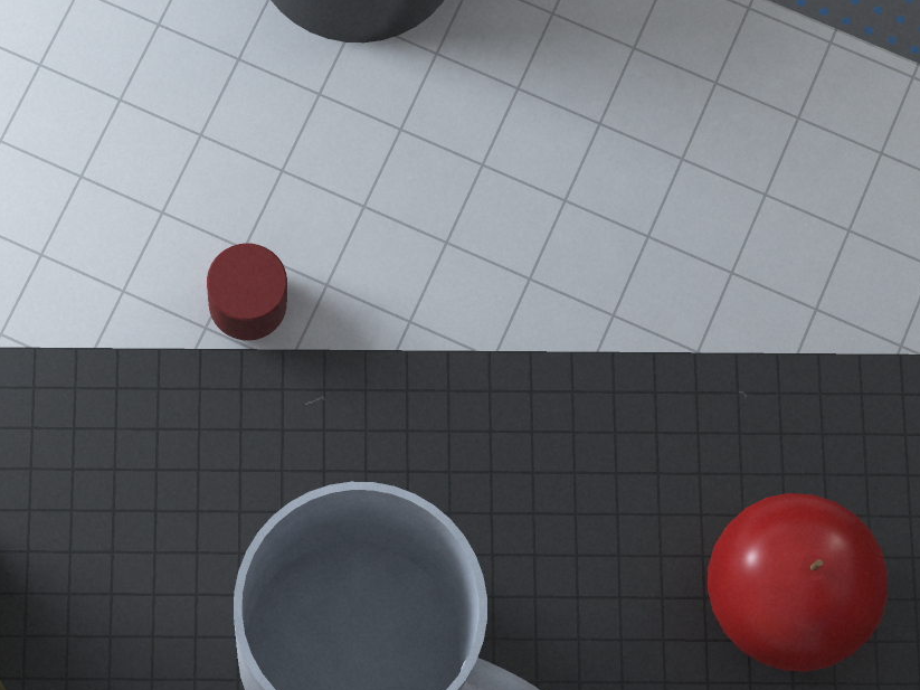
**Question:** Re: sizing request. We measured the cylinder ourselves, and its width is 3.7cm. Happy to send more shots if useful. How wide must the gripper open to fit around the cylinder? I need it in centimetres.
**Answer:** No need to estimate: it's 3.7cm.

